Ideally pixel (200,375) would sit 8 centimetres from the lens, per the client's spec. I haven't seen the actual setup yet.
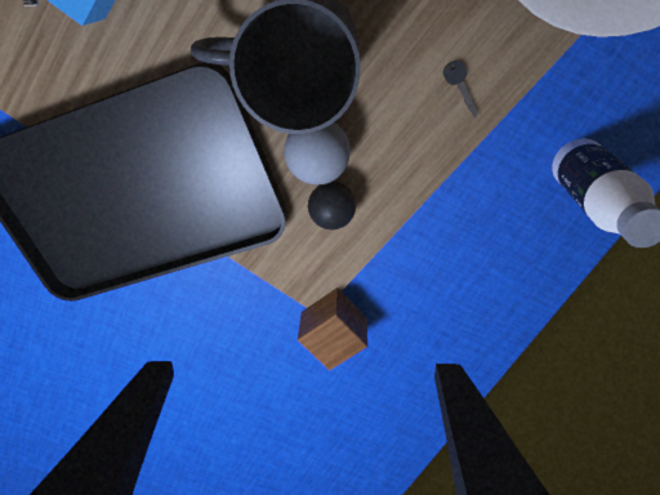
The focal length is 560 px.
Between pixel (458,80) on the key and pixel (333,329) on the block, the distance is 25 centimetres.
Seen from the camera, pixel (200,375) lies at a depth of 64 centimetres.
